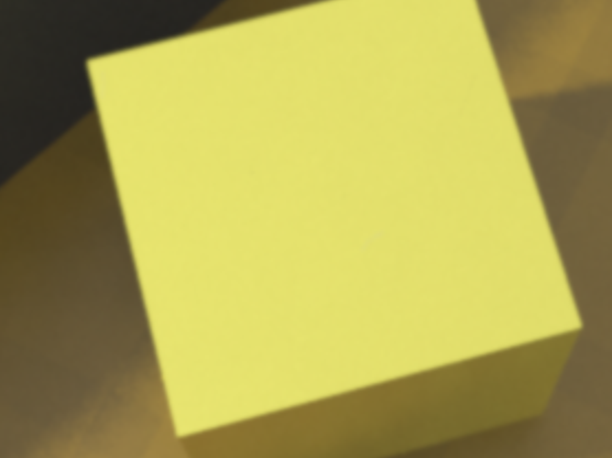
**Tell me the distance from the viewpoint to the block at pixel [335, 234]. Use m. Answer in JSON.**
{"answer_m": 0.245}

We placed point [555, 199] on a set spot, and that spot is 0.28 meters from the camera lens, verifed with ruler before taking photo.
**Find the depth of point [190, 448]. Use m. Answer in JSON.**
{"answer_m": 0.225}

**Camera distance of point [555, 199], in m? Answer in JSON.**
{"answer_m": 0.28}

